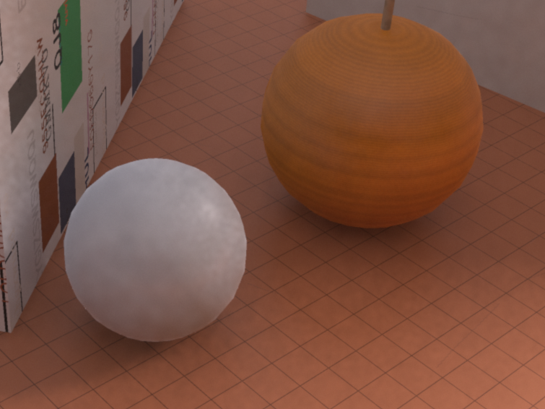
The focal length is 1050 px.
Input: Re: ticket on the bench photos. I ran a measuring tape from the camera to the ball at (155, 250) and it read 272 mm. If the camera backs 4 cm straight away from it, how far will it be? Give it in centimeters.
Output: 31.2 cm
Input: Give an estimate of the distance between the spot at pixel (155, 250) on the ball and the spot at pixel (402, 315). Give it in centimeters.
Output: 9 cm
